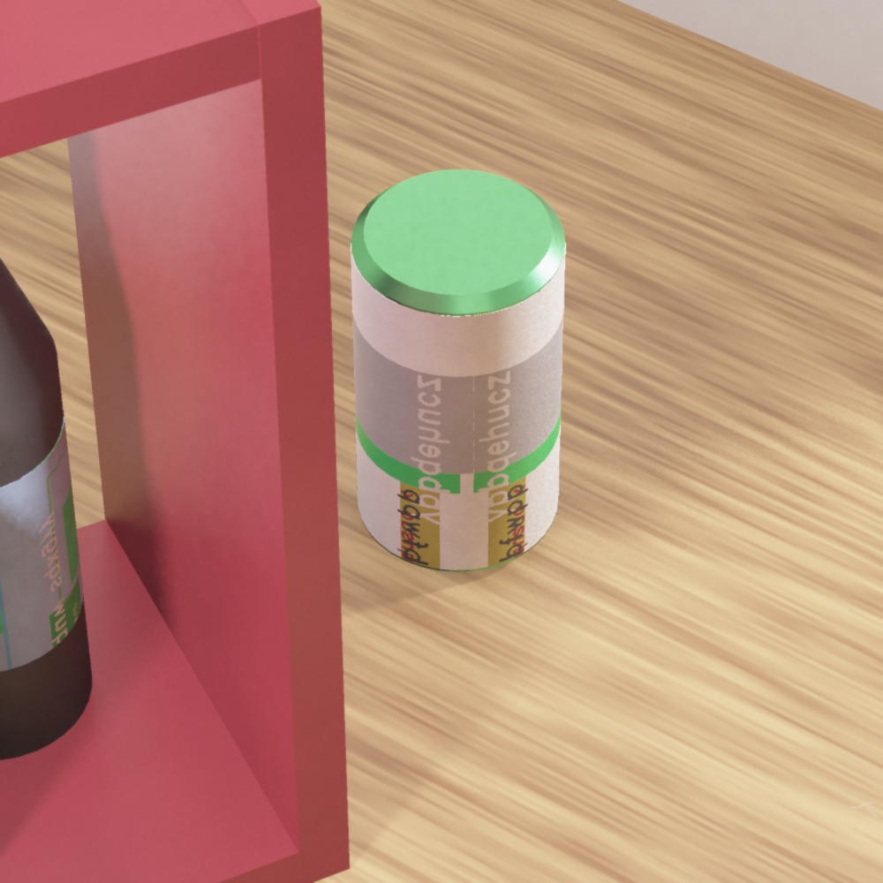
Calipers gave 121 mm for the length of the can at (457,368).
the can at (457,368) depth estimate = 997 mm
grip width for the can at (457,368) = 59 mm
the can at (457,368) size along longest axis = 121 mm
